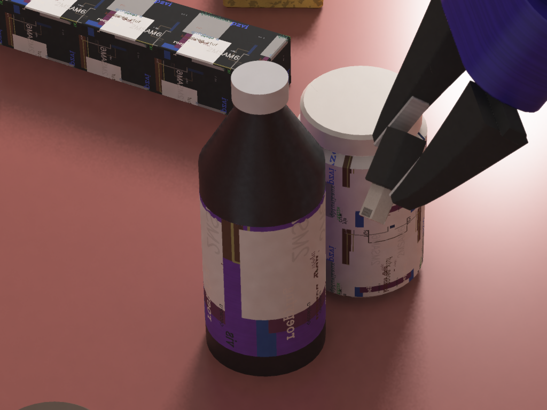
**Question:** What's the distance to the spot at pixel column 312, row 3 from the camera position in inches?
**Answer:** 63.8 inches

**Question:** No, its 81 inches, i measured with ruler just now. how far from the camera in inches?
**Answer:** 81 inches

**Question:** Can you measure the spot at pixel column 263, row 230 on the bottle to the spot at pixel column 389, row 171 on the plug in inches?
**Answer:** 13.1 inches

